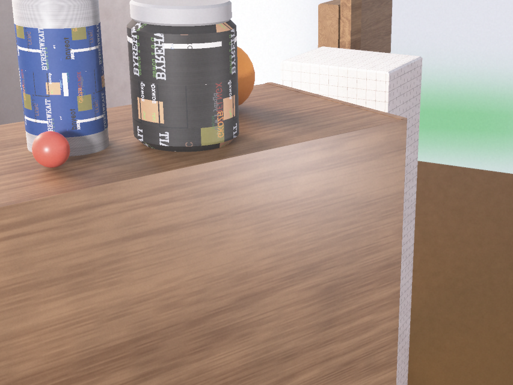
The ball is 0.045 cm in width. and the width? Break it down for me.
0.045 cm can't be right, so I'll go by the picture.
Distance ≈ 71.5 cm
Endpoints: (34, 140), (67, 157)
Span in the image = √((67 - 34)² + (157 - 140)²) = 37 px
Focal length ≈ 980 px
True span = distance · span in the image / focal length = 71.5 · 37 / 980 = 2.7 cm
